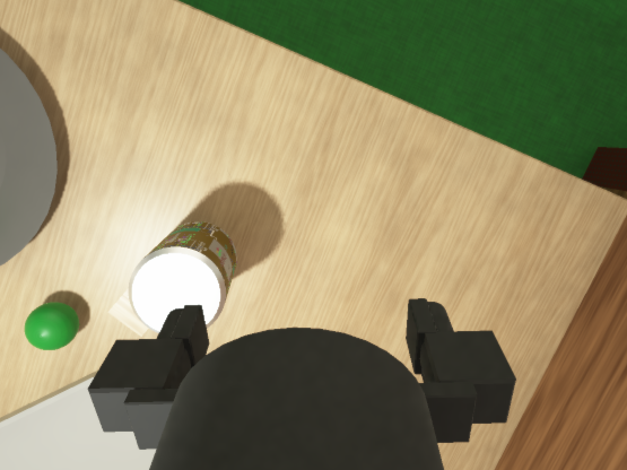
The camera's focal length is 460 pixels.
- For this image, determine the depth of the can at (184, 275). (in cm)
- 35.3 cm
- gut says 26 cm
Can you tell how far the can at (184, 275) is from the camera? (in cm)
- 35.3 cm
